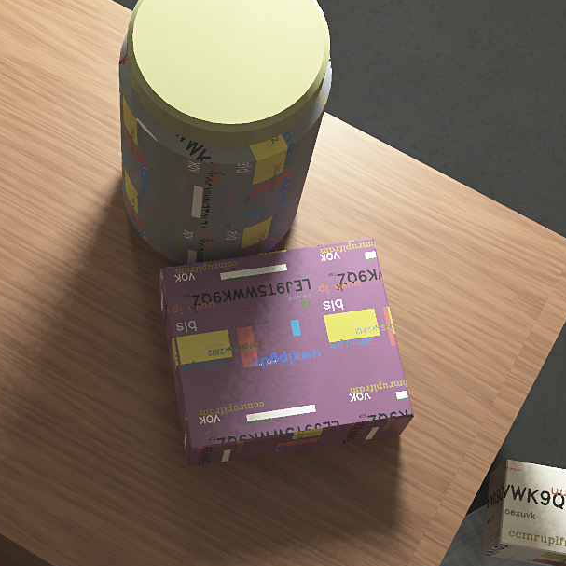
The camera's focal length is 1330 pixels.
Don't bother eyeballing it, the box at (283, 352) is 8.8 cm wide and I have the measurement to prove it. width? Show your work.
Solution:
True size = 8.8 cm (your figure)
No estimate is needed, so the answer is 8.8 cm.
